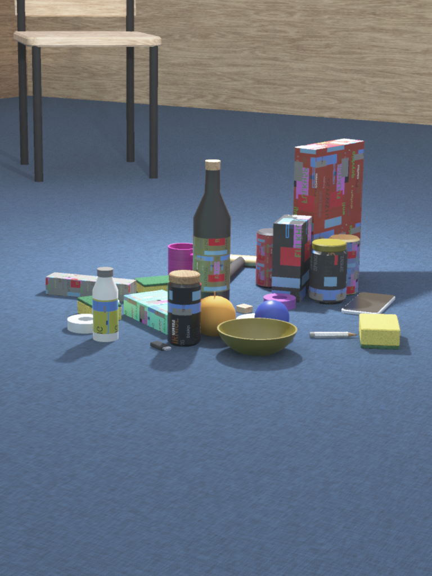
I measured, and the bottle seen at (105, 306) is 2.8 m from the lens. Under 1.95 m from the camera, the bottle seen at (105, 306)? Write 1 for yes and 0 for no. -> 0
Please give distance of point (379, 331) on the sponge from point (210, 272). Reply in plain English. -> Between point (379, 331) on the sponge and point (210, 272), the distance is 0.48 m.
